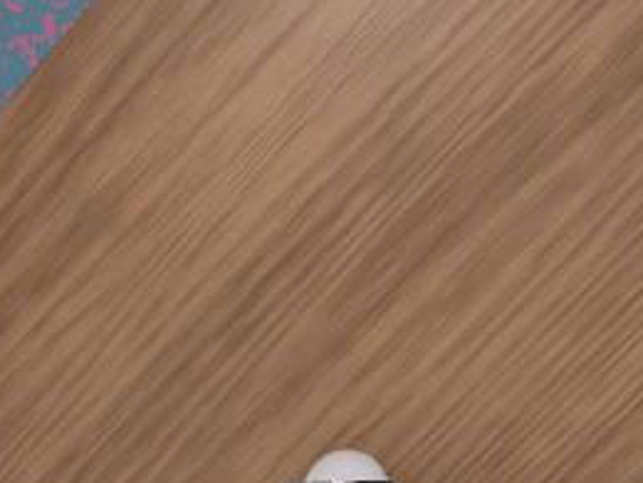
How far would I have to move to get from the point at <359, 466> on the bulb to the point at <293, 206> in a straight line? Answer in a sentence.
Measured in 3D, the distance from the point at <359, 466> on the bulb to the point at <293, 206> is 8.3 cm.
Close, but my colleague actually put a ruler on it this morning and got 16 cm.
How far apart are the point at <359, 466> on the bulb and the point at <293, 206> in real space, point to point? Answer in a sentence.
The Euclidean distance from the point at <359, 466> on the bulb to the point at <293, 206> measures 16 cm.
